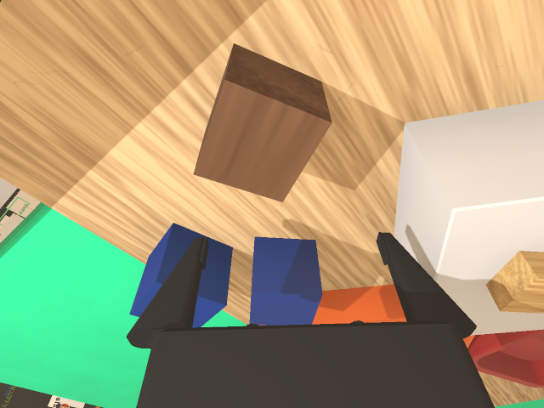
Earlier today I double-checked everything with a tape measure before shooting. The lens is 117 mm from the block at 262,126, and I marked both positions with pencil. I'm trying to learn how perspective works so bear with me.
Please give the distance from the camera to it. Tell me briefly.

The block at 262,126 sits 117 mm from the camera.

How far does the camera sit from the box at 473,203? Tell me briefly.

The depth at the box at 473,203 is 113 mm.

